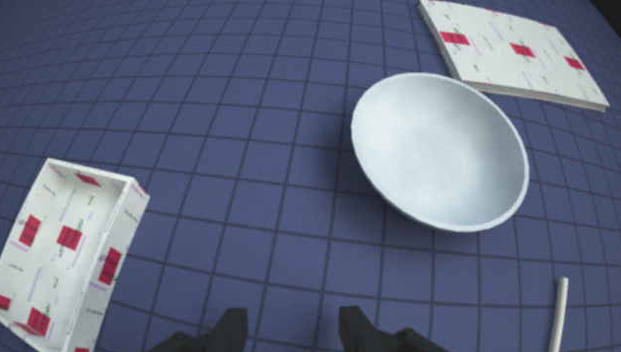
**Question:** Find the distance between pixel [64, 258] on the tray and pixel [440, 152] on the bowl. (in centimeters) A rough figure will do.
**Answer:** 26

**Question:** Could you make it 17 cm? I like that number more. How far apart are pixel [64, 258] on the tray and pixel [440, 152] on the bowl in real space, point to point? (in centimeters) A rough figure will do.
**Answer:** 26

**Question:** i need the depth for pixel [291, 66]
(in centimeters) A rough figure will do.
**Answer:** 25

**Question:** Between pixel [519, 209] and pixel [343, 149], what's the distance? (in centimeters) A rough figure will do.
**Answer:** 13

